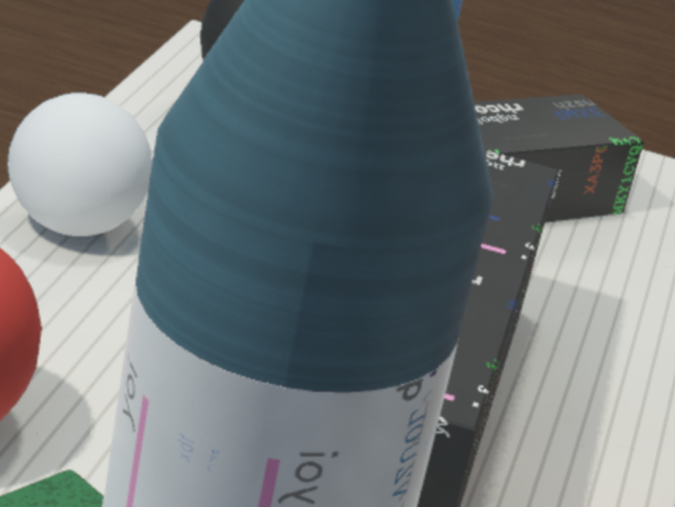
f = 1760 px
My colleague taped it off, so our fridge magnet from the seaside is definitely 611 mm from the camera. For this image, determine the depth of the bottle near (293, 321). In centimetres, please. 36.8 cm.
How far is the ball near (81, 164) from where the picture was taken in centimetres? 68.2 cm.
